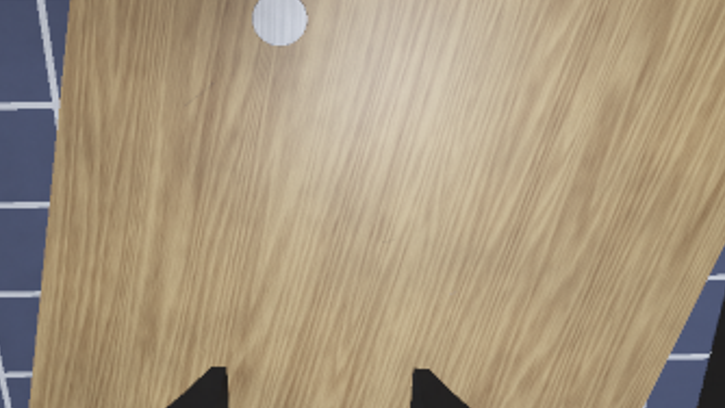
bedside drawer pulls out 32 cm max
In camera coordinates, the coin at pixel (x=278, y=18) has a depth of 22.5 cm.
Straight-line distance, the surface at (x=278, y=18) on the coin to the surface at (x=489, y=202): 10.6 cm.
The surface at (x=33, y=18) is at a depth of 22 cm.
